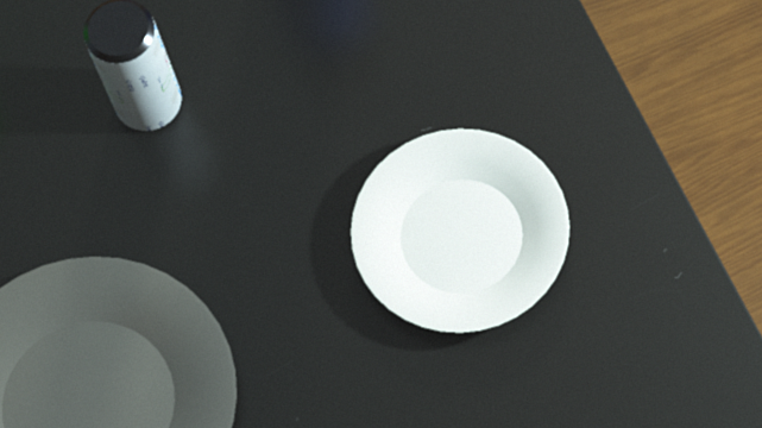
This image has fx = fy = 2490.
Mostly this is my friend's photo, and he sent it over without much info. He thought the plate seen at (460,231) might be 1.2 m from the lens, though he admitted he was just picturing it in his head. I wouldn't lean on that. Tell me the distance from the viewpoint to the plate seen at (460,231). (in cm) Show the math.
Real size ≈ 16.6 cm
Endpoints: (385, 305), (534, 155)
Size in the image = √((534 − 385)² + (305 − 155)²) = 211 px
Distance = focal length × real size ÷ size in the image = 2490 × 16.6 ÷ 211 = 195.9 cm
